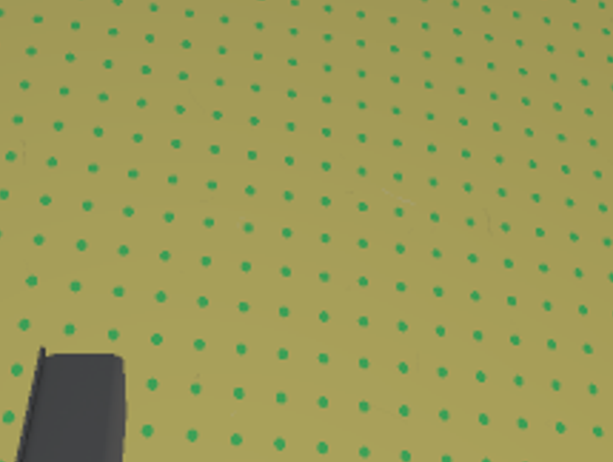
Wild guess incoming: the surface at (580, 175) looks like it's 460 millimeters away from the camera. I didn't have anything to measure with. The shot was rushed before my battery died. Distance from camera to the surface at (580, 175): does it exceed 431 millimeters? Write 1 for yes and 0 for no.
0

